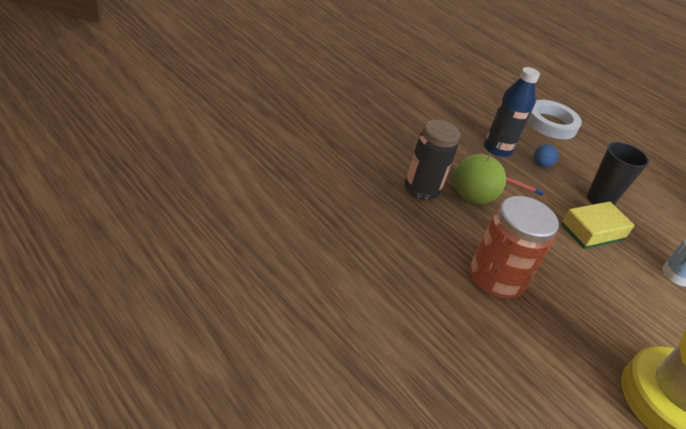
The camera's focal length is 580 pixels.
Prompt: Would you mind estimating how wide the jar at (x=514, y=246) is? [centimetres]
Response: Around 8 cm.

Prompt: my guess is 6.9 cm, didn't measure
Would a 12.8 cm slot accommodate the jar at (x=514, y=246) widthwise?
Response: Yes.

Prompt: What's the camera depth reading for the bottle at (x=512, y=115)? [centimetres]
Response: Around 101.3 cm.

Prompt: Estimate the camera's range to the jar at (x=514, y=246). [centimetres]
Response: Around 73.6 cm.

